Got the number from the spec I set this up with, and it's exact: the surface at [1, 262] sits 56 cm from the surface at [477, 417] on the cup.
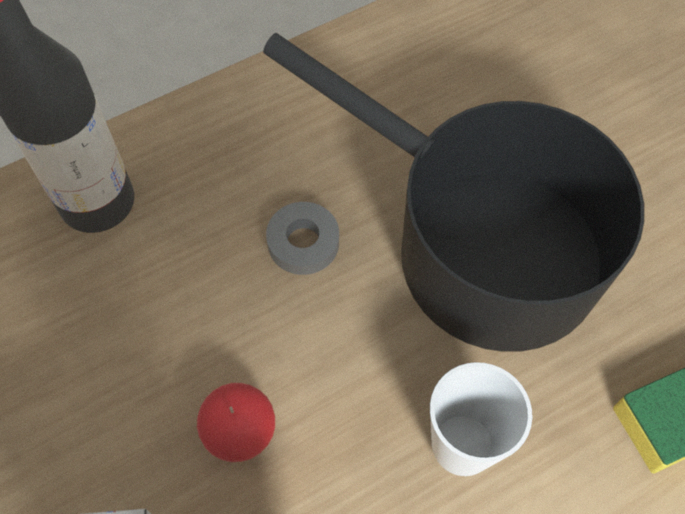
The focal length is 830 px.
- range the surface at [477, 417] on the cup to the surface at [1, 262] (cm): 56
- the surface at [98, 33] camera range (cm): 213.3
